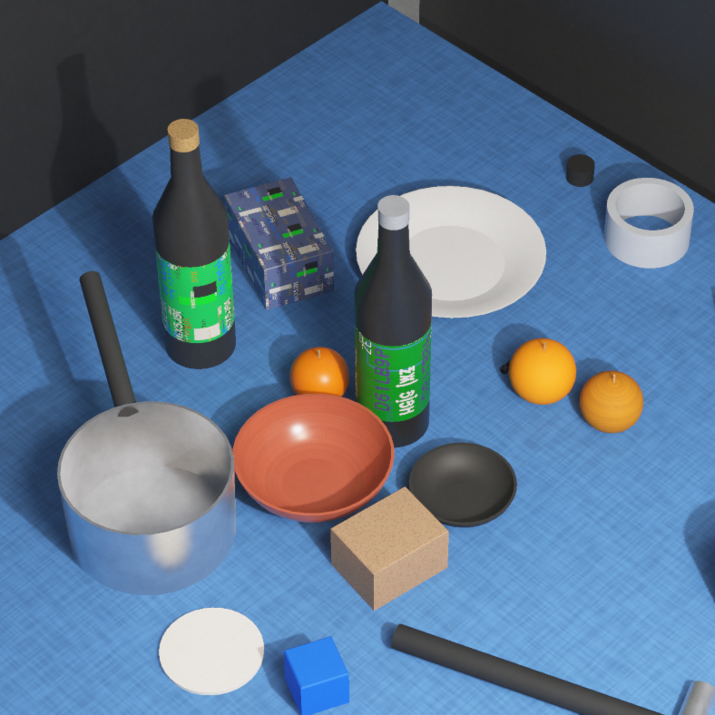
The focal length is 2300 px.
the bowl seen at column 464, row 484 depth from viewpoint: 2.31 metres
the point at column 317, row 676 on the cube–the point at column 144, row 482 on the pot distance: 0.33 metres
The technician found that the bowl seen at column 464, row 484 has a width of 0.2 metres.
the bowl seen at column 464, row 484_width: 0.2 metres
